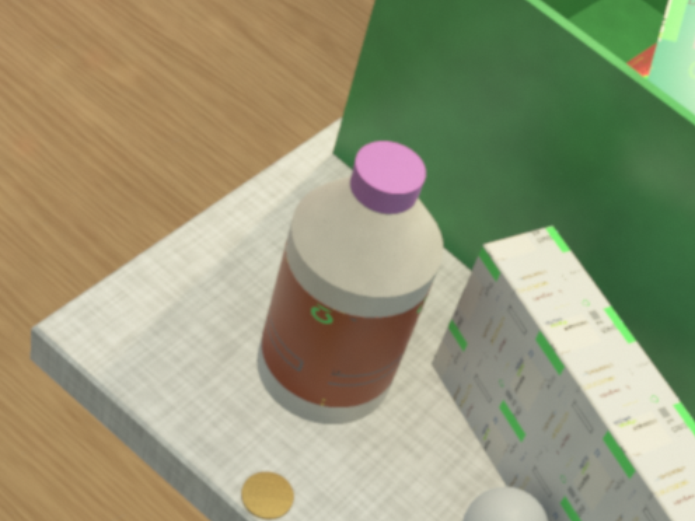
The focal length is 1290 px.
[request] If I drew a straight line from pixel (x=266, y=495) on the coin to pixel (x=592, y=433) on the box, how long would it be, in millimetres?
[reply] approx. 152 mm
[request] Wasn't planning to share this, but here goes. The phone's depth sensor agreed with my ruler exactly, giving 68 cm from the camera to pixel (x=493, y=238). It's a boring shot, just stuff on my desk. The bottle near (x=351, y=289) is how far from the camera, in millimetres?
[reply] approx. 545 mm
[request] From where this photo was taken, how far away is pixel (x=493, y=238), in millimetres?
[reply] 680 mm
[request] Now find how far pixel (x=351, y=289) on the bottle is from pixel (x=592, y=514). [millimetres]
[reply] approx. 145 mm
